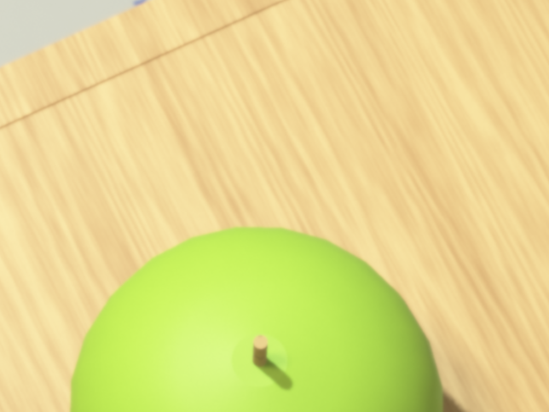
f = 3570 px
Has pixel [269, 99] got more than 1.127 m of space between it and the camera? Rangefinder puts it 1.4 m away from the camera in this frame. Yes
